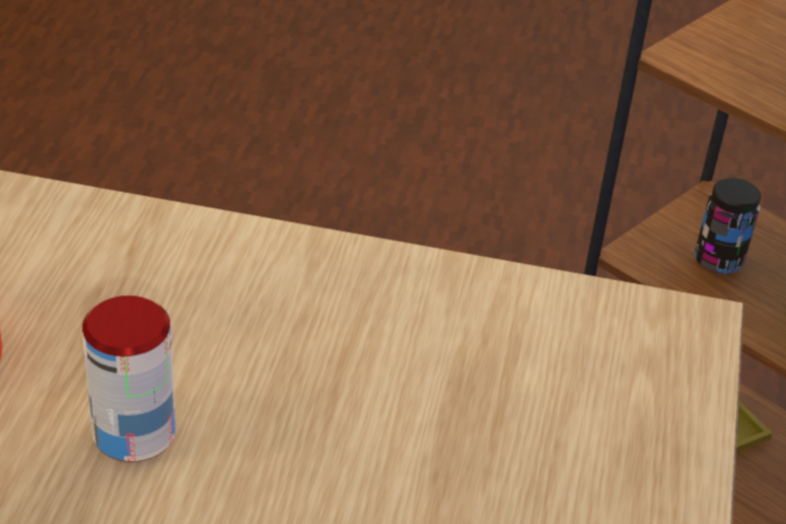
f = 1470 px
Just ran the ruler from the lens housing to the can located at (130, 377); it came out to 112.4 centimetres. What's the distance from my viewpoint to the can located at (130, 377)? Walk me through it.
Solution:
Distance ≈ 112.4 cm (as stated)
There's nothing to calculate: the depth is 112.4 cm.
